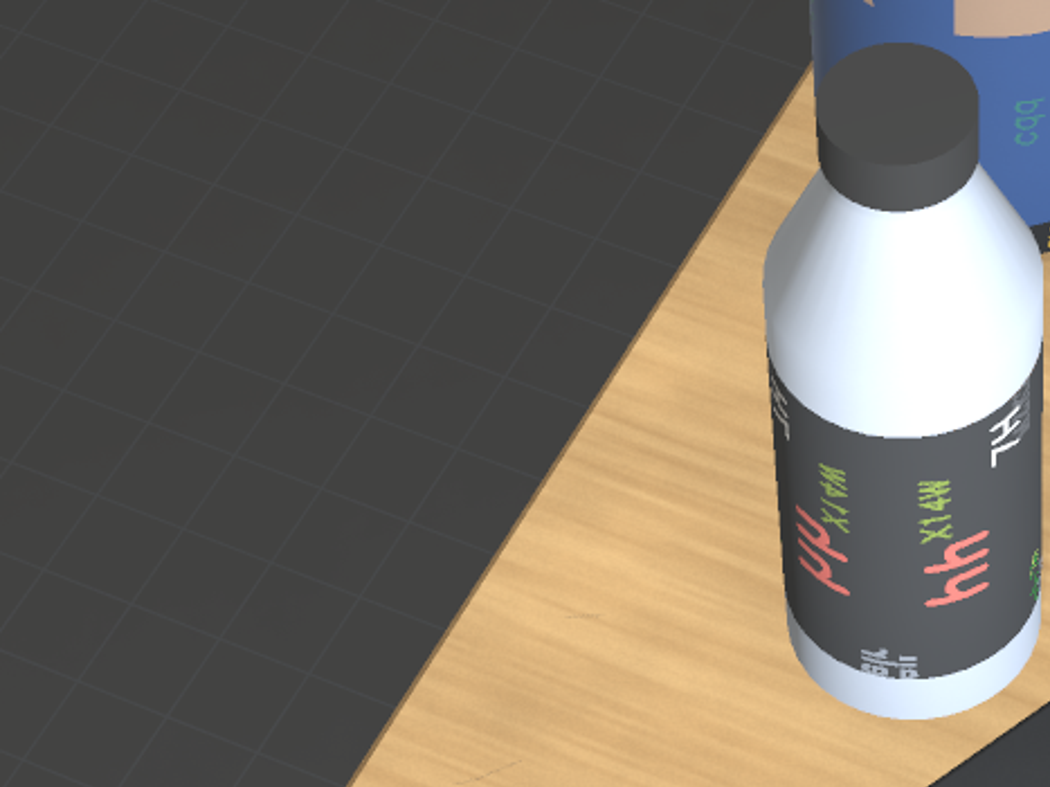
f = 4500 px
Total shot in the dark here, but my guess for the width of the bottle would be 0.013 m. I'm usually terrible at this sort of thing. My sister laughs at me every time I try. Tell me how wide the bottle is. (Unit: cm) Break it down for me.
Distance from the camera: about 86.9 cm
Opposite edges: (770, 381), (1042, 381)
Apparent span = 1042 - 770 = 272 px
Real span = distance from the camera * apparent span / focal length = 86.9 * 272 / 4500 = 5.3 cm
